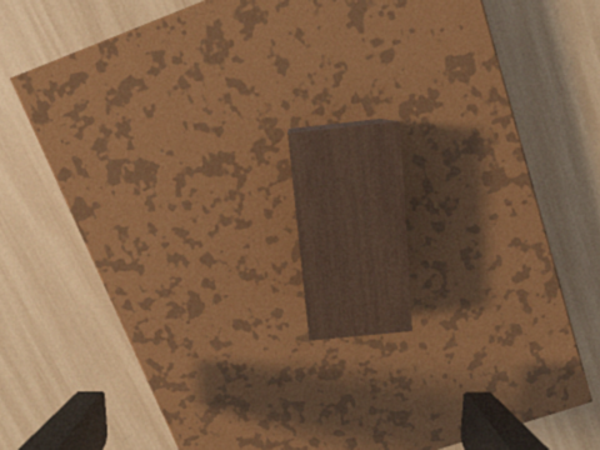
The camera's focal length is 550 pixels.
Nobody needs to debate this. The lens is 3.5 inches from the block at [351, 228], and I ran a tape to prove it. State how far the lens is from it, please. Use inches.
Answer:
The camera is 3.5 inches from the block at [351, 228].
